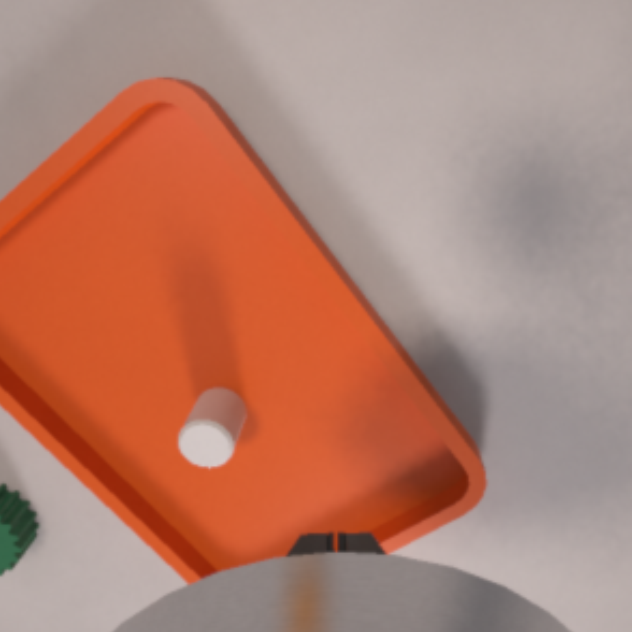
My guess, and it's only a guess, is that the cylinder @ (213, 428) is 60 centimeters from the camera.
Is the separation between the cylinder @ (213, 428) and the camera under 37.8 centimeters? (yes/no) yes
